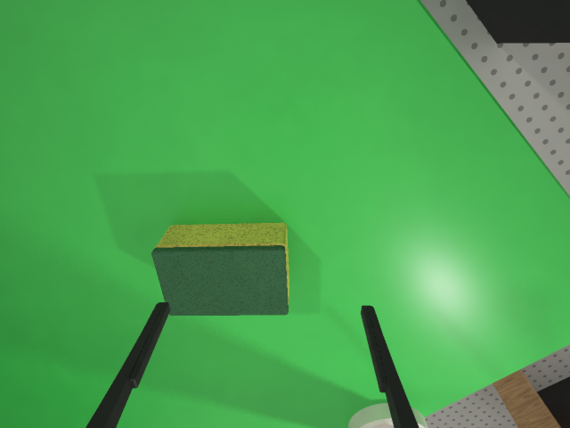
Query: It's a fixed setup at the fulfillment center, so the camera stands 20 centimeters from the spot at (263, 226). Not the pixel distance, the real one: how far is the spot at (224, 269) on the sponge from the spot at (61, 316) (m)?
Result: Taking depth into account, the spot at (224, 269) on the sponge and the spot at (61, 316) are 0.159 m apart.
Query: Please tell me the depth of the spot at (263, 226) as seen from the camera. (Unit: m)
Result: In camera coordinates, the spot at (263, 226) has a depth of 0.2 m.
